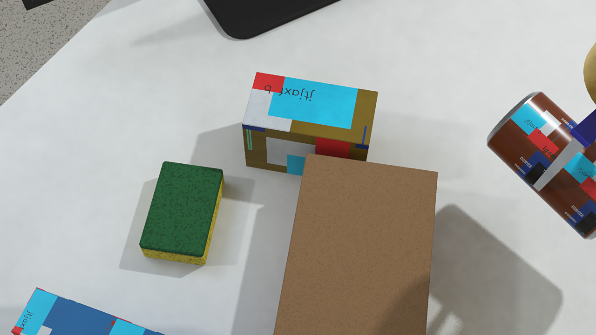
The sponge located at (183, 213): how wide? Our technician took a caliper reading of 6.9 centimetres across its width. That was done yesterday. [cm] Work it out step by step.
Physical size = 6.9 cm, as given
Answer: 6.9 cm
